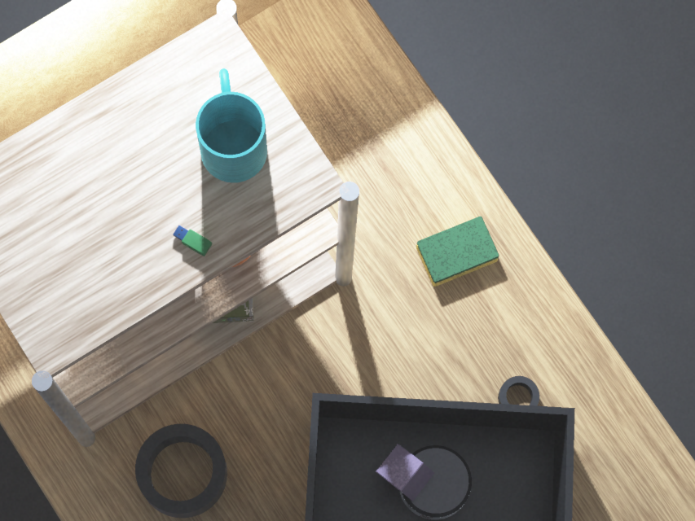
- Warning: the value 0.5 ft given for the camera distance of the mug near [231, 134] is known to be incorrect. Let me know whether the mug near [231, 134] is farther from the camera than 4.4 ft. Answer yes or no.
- yes
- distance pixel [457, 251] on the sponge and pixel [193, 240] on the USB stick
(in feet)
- 1.6 ft
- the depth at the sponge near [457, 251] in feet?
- 7.5 ft
